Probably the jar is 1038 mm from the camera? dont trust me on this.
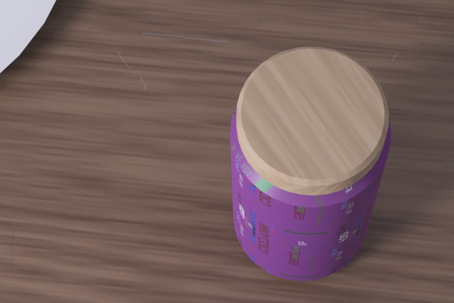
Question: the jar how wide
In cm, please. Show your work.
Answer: Depth ≈ 53.4 cm
Edge pixels: (231, 163), (385, 163)
Size in pixels = 385 − 231 = 154 px
Focal length ≈ 1240 px
Physical size = depth × size in pixels / focal length = 53.4 × 154 / 1240 = 6.6 cm
